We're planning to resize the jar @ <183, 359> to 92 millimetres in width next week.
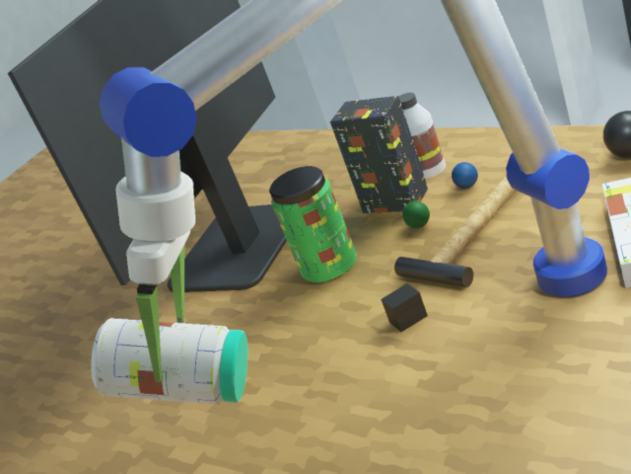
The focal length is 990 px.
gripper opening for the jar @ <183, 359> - 76 millimetres
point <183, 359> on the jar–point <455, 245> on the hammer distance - 501 millimetres
